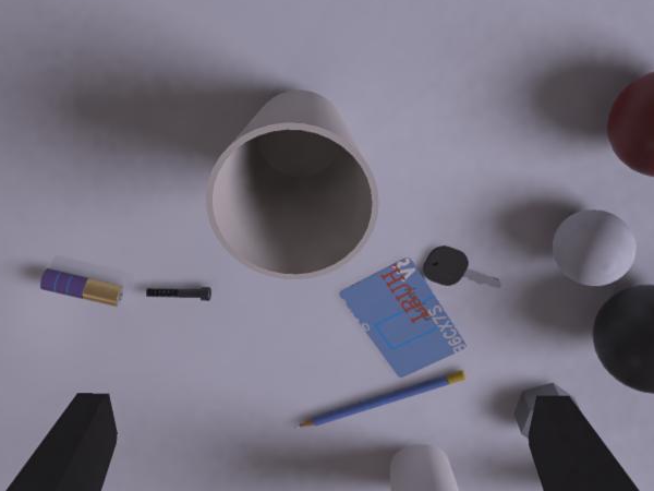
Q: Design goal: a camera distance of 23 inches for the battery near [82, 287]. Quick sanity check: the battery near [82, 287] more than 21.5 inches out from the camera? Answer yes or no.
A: no
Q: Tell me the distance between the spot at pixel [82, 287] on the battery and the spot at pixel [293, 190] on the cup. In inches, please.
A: 6.2
